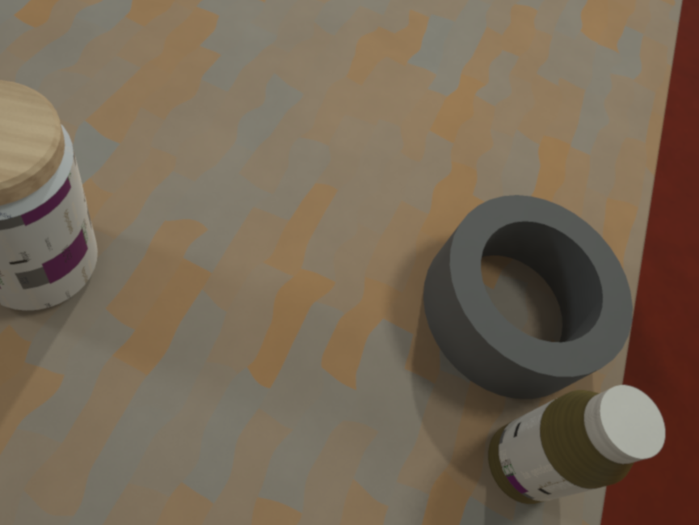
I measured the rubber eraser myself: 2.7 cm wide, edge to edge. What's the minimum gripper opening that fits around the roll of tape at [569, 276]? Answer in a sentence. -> Width-wise, the roll of tape at [569, 276] comes in at 10.9 cm.
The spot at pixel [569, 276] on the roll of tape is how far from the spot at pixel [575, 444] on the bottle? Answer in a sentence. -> The Euclidean distance from the spot at pixel [575, 444] on the bottle to the spot at pixel [569, 276] on the roll of tape measures 14 cm.
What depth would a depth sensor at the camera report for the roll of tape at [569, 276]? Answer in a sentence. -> The roll of tape at [569, 276] sits 40.1 cm from the camera.
